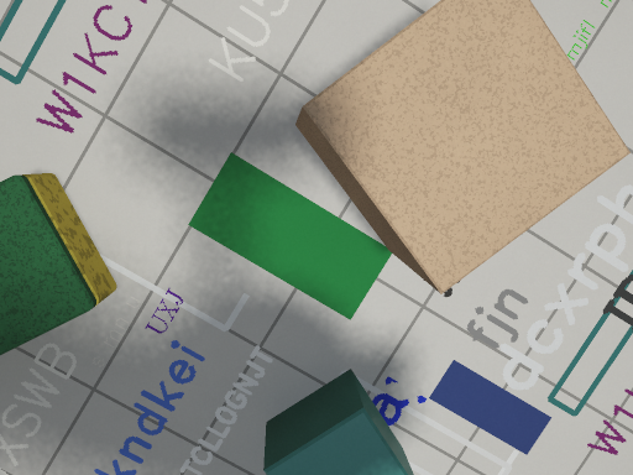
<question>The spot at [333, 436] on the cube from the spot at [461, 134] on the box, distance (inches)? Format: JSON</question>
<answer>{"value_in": 5.1}</answer>
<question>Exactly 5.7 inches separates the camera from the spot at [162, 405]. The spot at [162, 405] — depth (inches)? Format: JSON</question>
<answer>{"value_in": 5.7}</answer>
